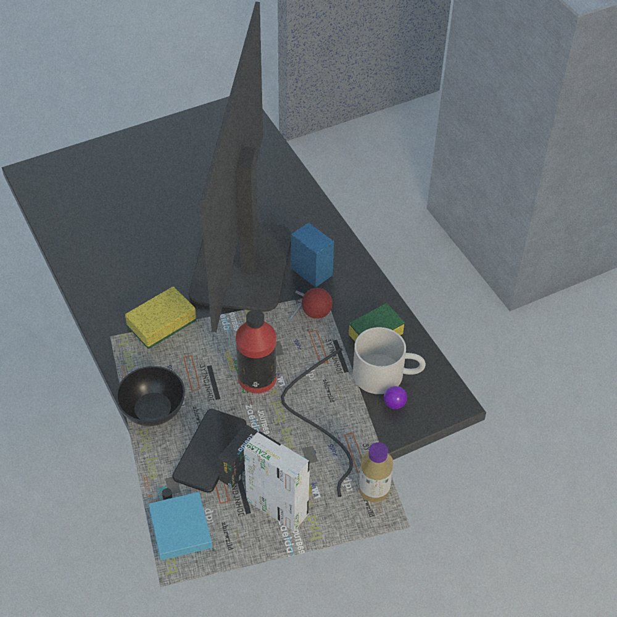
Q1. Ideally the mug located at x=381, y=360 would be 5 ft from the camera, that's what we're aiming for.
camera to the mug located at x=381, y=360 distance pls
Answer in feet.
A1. 6.6

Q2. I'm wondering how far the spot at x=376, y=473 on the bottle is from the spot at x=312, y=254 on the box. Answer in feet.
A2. 1.6

